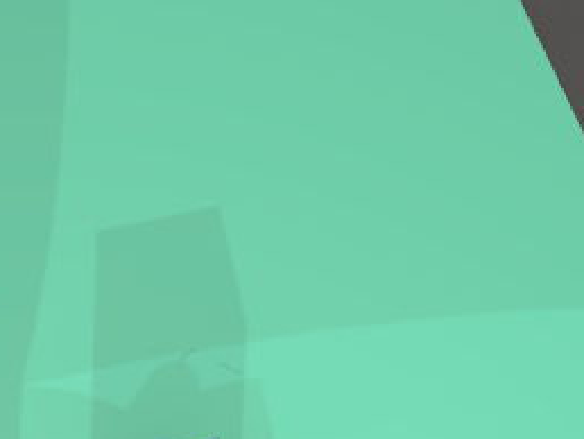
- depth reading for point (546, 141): 28 centimetres
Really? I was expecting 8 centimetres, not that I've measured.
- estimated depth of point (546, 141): 28 centimetres
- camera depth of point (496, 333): 27 centimetres
